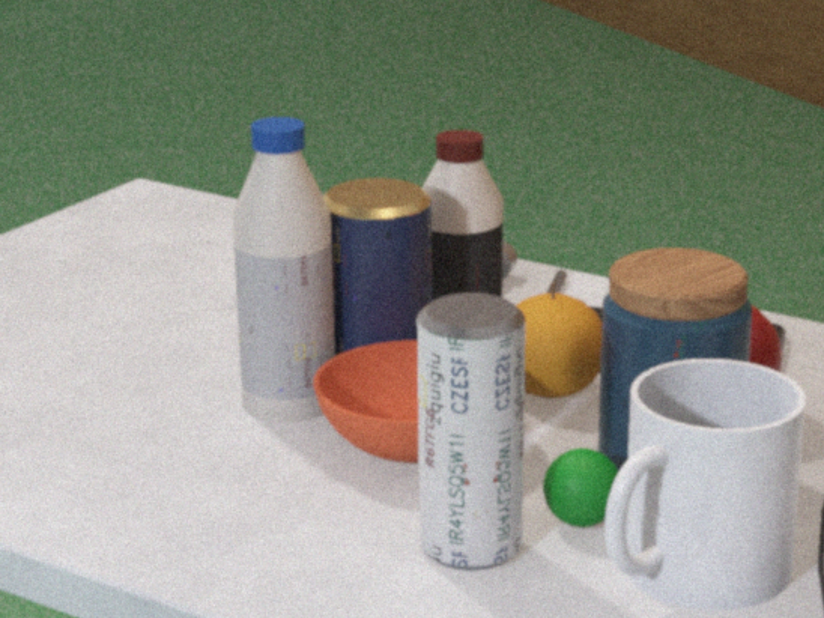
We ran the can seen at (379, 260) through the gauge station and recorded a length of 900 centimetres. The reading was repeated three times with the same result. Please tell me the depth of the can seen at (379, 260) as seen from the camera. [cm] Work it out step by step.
900 centimetres can't be right, so I'll go by the picture.
True span ≈ 10.0 cm
Edge pixels: (376, 178), (387, 341)
Apparent span = √((387 − 376)² + (341 − 178)²) = 163 px
Focal length ≈ 1880 px
Depth = focal length × true span / apparent span = 1880 × 10.0 / 163 = 115.3 cm
